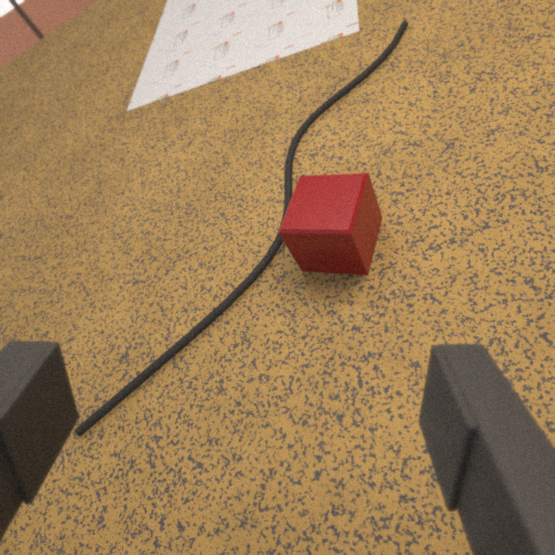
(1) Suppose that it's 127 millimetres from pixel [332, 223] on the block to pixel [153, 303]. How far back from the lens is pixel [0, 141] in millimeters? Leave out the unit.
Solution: 502
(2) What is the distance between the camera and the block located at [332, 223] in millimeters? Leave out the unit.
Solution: 213
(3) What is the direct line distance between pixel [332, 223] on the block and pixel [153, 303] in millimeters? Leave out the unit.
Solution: 127
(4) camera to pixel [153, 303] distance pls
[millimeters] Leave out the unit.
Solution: 281
